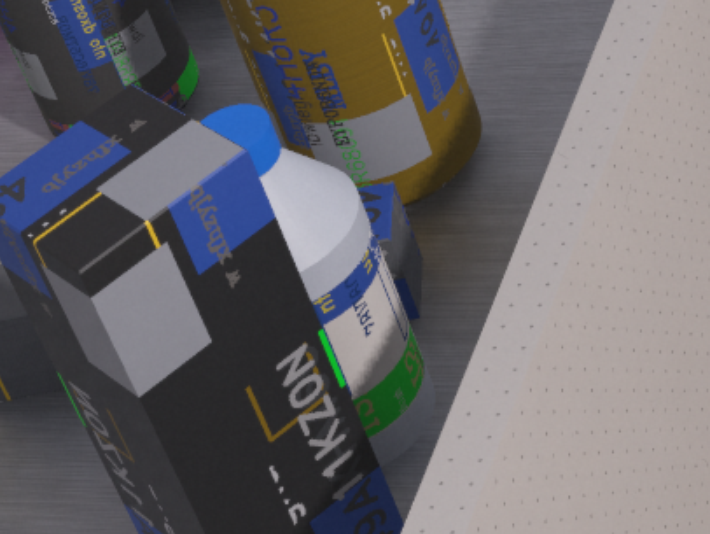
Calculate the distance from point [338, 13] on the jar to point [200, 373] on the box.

~23.7 centimetres

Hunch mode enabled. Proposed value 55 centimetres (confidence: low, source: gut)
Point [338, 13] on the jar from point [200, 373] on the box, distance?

~23.7 centimetres

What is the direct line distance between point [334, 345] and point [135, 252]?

~15.6 centimetres

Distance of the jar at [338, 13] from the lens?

~106.7 centimetres

